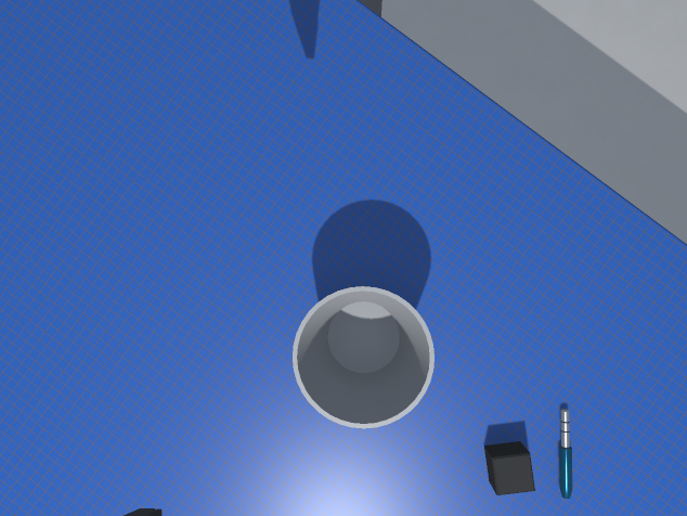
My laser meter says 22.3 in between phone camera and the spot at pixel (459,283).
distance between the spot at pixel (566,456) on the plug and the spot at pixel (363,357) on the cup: 8.9 in
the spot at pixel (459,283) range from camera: 22.3 in
